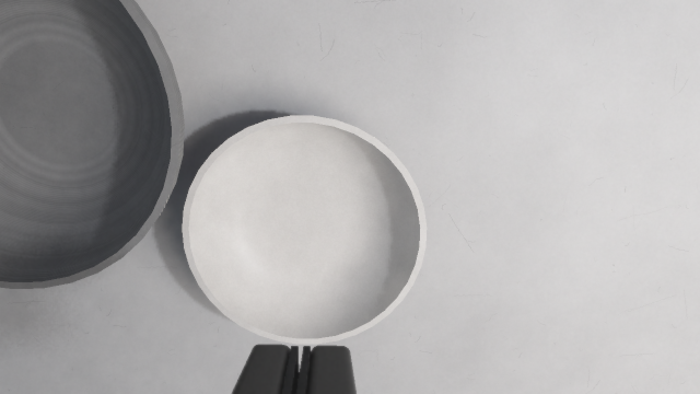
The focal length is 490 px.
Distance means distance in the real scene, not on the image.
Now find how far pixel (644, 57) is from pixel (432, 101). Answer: 10 centimetres
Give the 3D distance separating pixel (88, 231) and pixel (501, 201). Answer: 19.9 centimetres
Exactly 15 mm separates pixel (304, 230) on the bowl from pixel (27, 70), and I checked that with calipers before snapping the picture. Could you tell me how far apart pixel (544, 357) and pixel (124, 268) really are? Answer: 23.3 centimetres
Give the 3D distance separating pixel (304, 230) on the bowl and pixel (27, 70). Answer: I think there's been a mix-up: it looks like 14.6 centimetres, not 15 mm.
